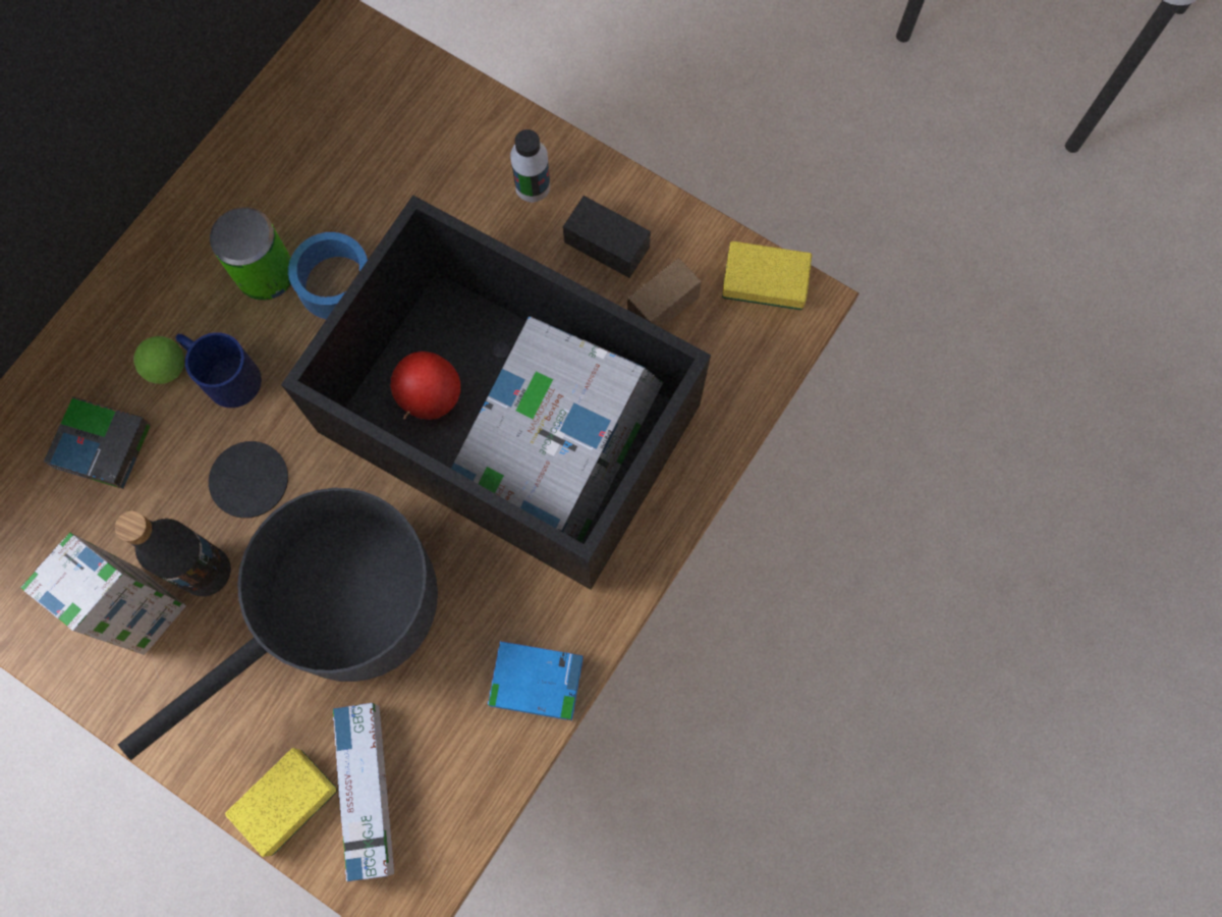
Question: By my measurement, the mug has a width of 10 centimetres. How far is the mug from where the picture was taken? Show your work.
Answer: True span = 10.0 cm, as given
Edges: (197, 339), (248, 402)
Apparent span = √((248 - 197)² + (402 - 339)²) = 81 px
Focal length ≈ 1230 px
Depth = focal length × true span / apparent span = 1230 × 10.0 / 81 = 151.9 cm
